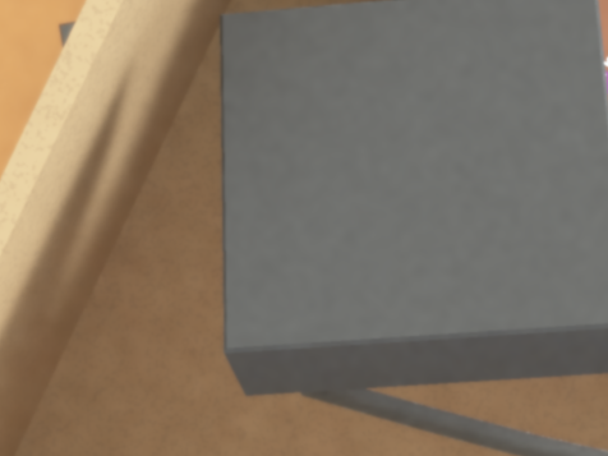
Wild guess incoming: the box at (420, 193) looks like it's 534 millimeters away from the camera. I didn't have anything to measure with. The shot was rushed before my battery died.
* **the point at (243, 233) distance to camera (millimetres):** 394
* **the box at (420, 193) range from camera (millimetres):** 393
